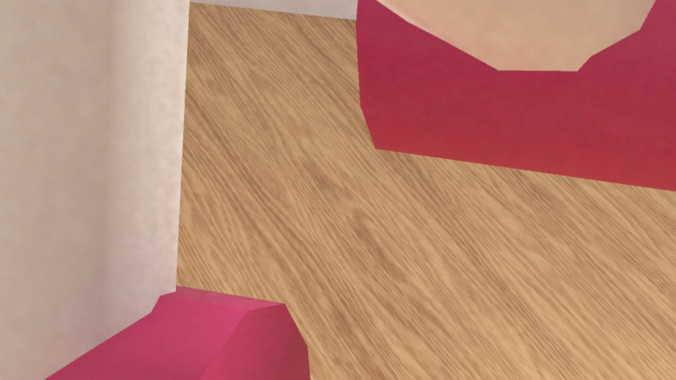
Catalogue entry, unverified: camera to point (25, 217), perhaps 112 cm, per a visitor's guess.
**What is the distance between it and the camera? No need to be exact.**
Around 30 cm.

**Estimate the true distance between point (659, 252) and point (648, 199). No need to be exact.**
Around 14 cm.

